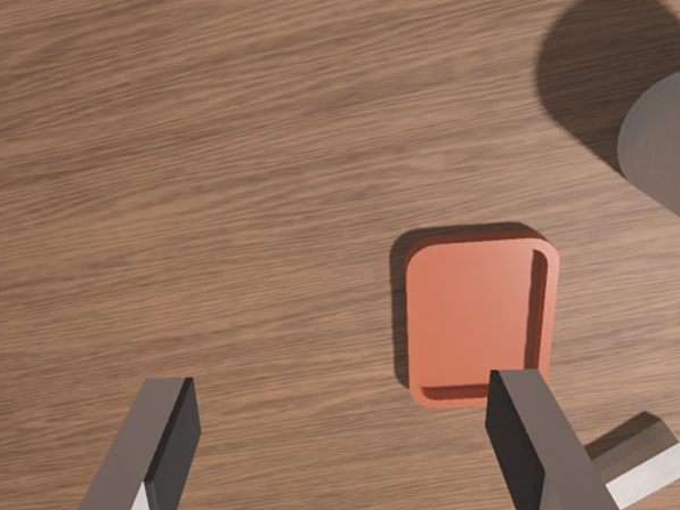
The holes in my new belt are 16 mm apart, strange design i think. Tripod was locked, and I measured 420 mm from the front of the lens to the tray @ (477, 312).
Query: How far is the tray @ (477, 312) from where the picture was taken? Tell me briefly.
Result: Depth: 420 mm.
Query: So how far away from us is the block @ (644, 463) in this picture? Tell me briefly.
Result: 453 mm.
